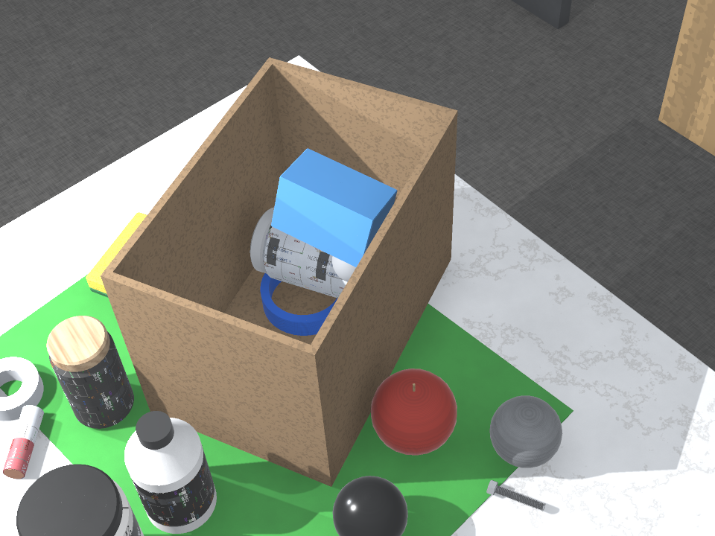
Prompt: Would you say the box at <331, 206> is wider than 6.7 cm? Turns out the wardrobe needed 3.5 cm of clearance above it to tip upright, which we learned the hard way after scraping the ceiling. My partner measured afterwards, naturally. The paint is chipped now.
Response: yep

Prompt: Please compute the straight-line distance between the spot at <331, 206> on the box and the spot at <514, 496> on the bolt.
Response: The straight-line distance between the spot at <331, 206> on the box and the spot at <514, 496> on the bolt is 31.4 cm.

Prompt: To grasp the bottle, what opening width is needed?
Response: The true width of the bottle is 6.4 cm.

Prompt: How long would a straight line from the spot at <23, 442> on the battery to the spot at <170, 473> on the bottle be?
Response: A straight line from the spot at <23, 442> on the battery to the spot at <170, 473> on the bottle would be 20.1 cm long.

